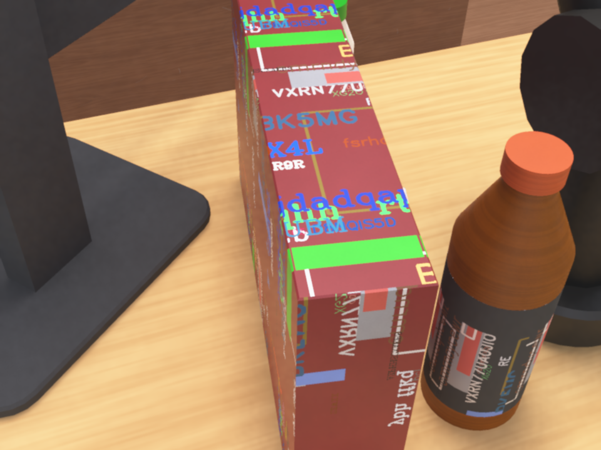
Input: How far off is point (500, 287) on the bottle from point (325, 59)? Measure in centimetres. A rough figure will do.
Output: 15 cm.
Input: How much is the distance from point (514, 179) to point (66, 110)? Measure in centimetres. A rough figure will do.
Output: 79 cm.
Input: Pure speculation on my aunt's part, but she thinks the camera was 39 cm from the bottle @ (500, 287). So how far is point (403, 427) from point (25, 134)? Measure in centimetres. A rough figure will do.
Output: 27 cm.
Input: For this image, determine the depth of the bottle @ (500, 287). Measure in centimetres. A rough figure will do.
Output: 38 cm.
